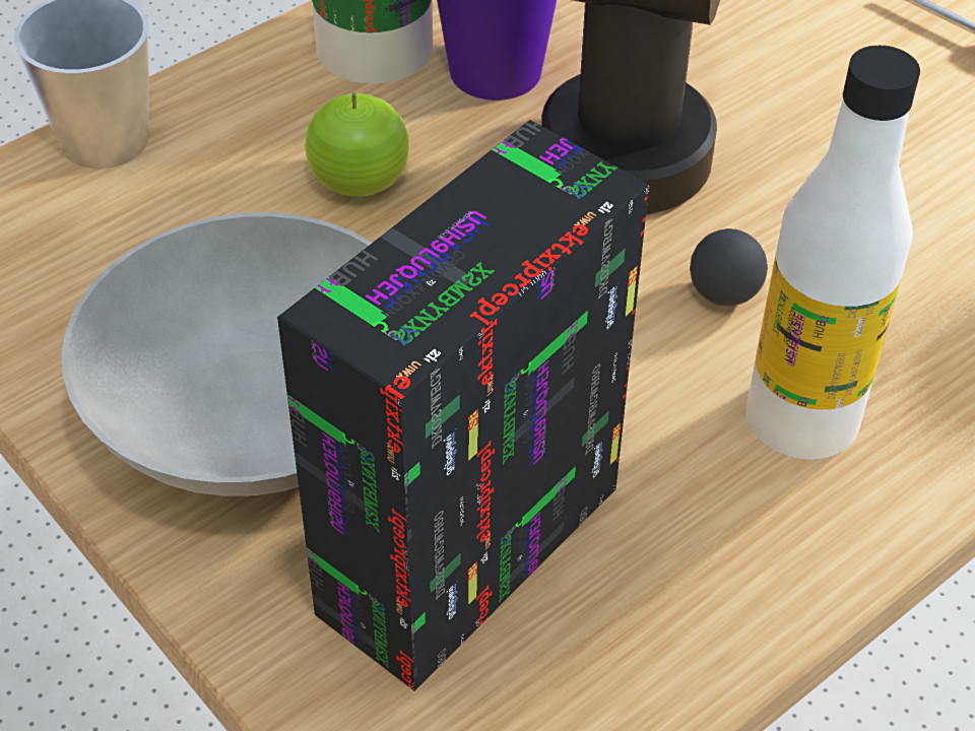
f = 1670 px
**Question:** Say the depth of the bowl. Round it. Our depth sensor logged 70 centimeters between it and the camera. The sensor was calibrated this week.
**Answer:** 70 centimeters.

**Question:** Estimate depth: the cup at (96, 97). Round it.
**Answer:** 74 centimeters.

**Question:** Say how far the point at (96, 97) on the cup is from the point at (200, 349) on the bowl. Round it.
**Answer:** 13 centimeters.

